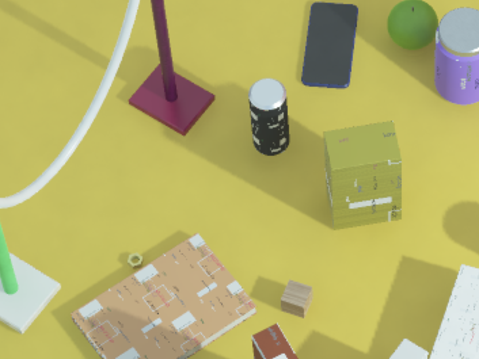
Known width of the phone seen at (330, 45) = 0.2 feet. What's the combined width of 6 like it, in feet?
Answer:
1.2 feet
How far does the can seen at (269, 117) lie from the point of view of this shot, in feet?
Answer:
10 feet
